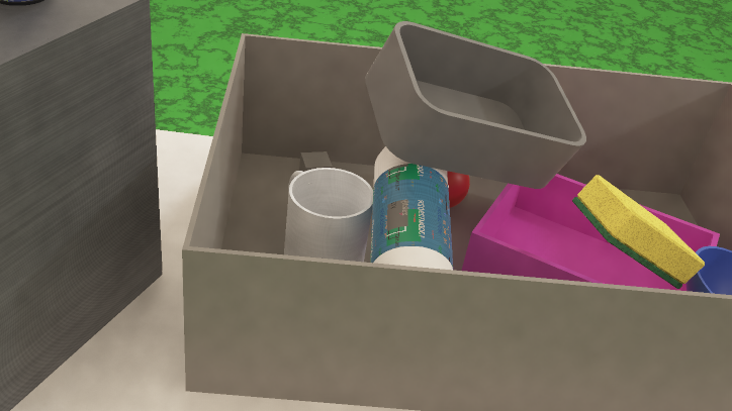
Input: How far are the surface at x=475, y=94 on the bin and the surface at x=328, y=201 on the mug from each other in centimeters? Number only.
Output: 21
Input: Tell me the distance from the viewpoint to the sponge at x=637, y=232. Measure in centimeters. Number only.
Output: 67.4
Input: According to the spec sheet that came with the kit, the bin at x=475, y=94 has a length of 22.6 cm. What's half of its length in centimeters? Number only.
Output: 11.3
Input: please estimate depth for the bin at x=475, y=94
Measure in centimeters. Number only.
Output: 86
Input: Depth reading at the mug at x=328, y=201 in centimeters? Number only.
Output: 83.3
